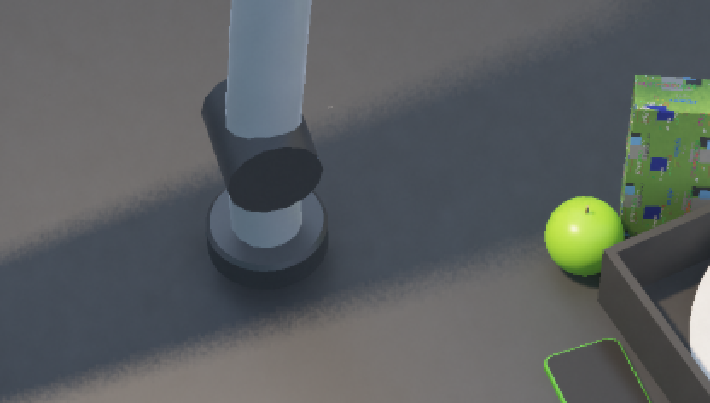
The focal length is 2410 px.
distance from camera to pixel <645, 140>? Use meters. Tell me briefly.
I'd estimate 2.07 m.
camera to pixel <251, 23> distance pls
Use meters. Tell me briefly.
1.91 m.
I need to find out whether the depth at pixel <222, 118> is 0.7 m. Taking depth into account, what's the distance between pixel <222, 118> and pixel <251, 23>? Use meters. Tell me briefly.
0.15 m
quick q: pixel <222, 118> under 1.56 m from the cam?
no
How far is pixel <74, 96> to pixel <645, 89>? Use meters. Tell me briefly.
Approximately 0.57 m.
